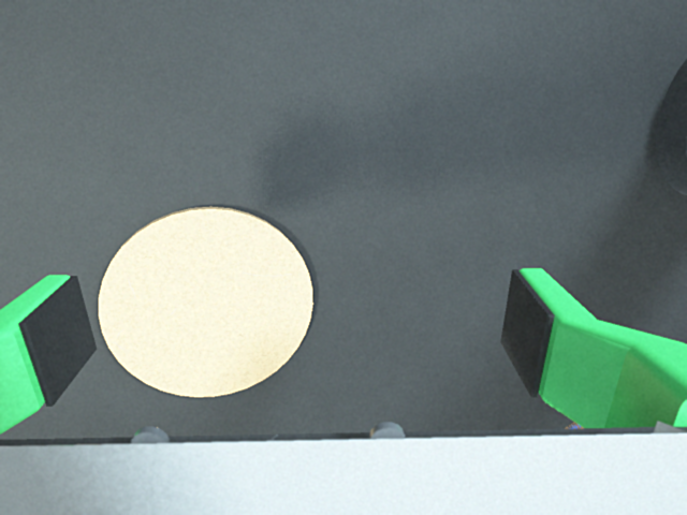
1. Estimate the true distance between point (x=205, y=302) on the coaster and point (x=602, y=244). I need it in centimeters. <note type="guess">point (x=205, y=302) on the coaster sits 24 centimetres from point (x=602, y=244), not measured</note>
21.3 cm
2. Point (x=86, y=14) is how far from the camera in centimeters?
16 cm
